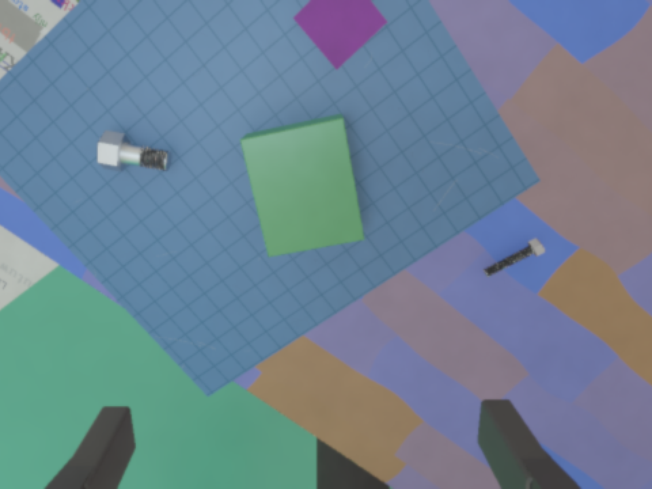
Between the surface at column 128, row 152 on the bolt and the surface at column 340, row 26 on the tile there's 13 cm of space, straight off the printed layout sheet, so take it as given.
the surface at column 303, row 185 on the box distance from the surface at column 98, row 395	44.1 cm
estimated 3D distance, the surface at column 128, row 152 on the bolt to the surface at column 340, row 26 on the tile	13 cm
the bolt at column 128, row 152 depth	26.4 cm
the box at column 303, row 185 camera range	26 cm
